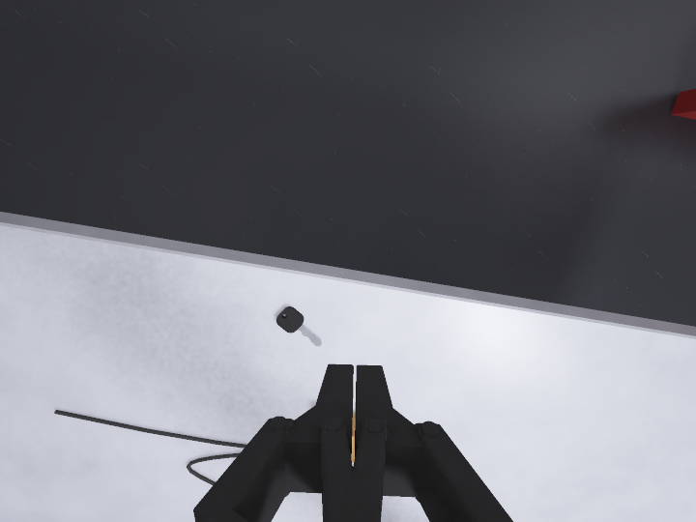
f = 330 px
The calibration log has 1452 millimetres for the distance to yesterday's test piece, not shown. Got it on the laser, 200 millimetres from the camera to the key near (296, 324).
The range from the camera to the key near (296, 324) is 200 millimetres.
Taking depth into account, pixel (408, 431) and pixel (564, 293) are 789 millimetres apart.
